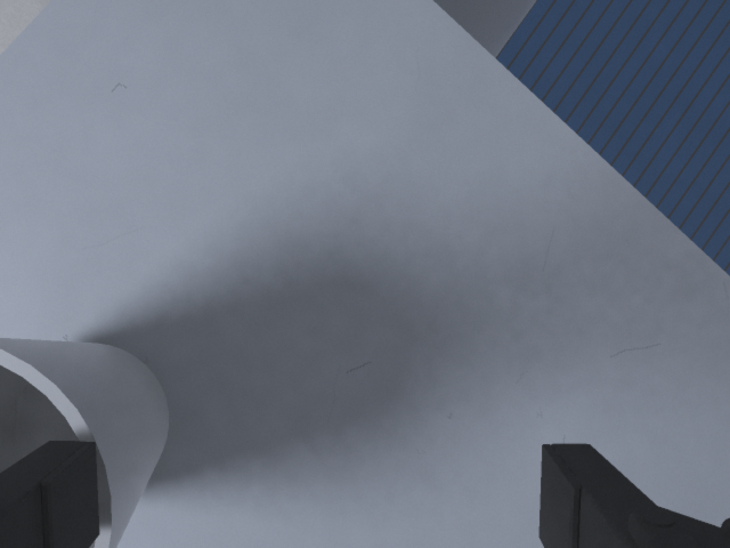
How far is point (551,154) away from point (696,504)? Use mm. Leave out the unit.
135
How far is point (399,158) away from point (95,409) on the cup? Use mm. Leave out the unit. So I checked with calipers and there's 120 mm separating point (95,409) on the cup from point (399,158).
120
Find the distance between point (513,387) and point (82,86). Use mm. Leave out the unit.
168
